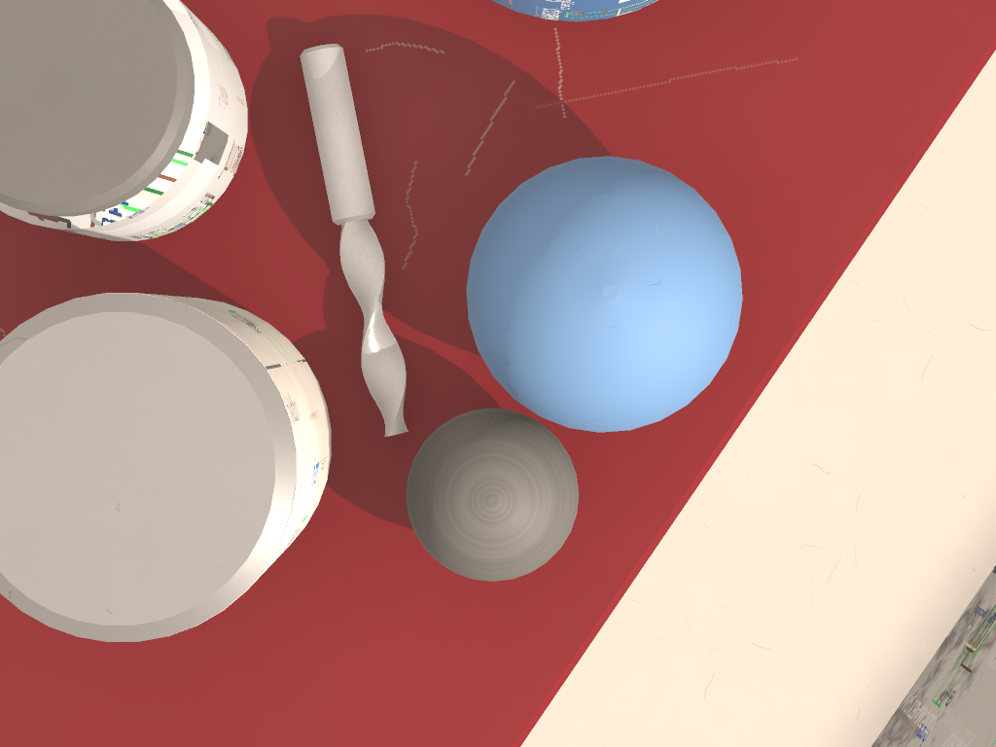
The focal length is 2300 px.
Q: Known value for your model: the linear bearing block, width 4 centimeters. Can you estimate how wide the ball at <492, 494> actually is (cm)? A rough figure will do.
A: 4 centimeters
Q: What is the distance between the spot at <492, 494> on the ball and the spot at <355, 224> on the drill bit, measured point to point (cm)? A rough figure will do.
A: 8 centimeters
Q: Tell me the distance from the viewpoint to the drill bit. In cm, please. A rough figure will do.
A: 58 centimeters
